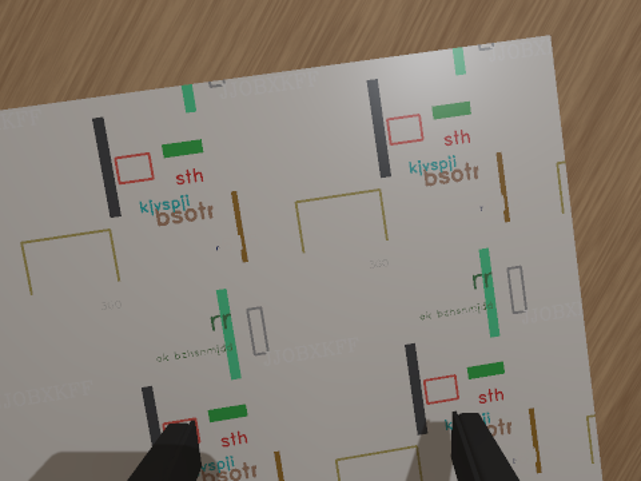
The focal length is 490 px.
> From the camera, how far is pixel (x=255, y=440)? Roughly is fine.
The z-distance from the camera to pixel (x=255, y=440) is 15 cm.
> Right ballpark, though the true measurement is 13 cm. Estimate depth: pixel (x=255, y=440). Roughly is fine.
The z-distance from the camera to pixel (x=255, y=440) is 13 cm.
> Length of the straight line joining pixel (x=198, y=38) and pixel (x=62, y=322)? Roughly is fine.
The Euclidean distance from pixel (x=198, y=38) to pixel (x=62, y=322) measures 8 cm.
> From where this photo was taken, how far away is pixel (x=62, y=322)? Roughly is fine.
The distance from the camera to pixel (x=62, y=322) is 13 cm.
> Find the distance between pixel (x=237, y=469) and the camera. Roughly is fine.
Pixel (x=237, y=469) is at a depth of 13 cm.
